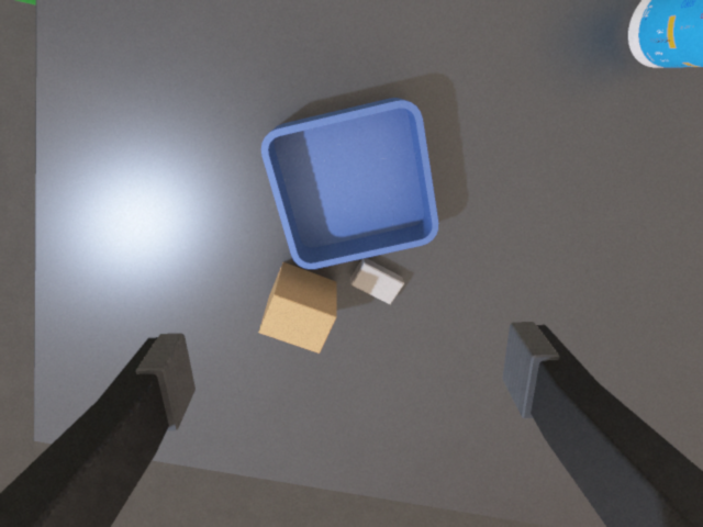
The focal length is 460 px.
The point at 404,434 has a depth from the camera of 0.587 meters.
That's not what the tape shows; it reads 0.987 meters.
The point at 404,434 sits 0.987 meters from the camera.
